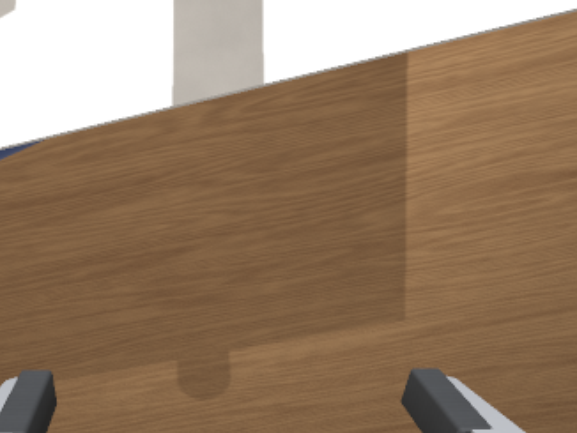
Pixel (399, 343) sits 132.3 centimeters from the camera.
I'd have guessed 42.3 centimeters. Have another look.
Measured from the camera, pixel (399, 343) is 132.3 centimeters away.
